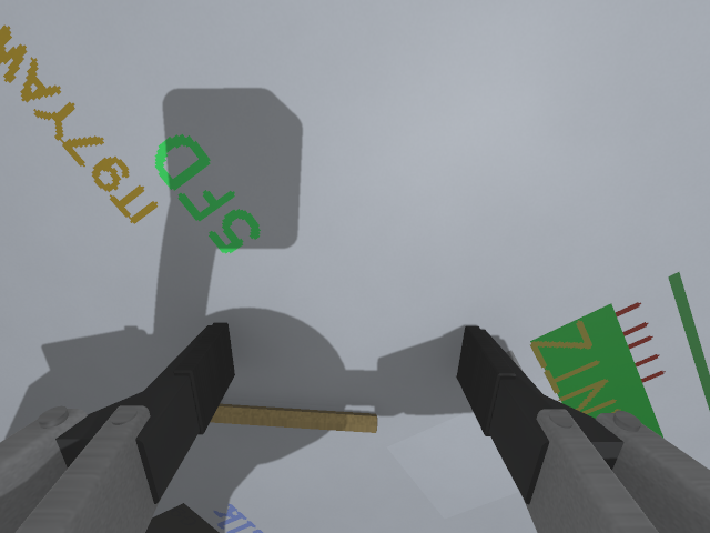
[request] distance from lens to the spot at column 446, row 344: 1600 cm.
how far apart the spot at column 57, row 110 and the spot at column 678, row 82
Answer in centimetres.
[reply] 17.3 cm
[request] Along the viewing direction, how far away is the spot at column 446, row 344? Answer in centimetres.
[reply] It looks closer to 11.1 cm, so I'd double-check that 1600 cm.
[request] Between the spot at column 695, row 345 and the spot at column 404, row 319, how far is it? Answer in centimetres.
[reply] 10.6 cm
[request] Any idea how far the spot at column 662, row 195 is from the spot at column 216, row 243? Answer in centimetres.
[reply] 14 cm
